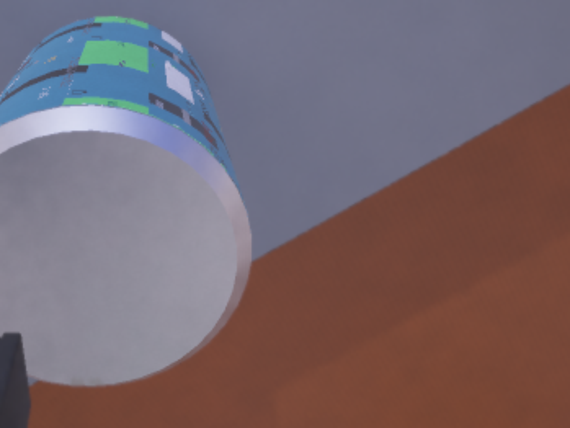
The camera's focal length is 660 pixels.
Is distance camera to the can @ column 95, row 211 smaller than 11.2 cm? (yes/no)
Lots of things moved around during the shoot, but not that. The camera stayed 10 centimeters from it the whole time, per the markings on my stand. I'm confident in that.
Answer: Yes
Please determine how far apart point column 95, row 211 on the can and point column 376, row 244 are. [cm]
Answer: 65.6 cm
